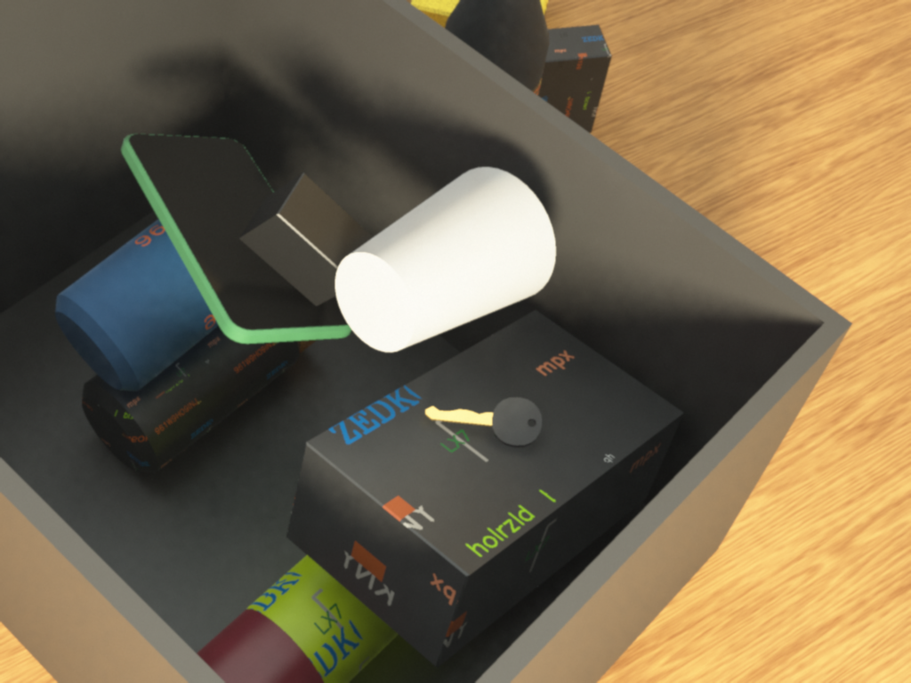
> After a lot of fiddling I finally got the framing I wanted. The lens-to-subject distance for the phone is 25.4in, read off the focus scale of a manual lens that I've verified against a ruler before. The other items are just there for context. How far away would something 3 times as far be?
76.2in.
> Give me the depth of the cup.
23.2in.
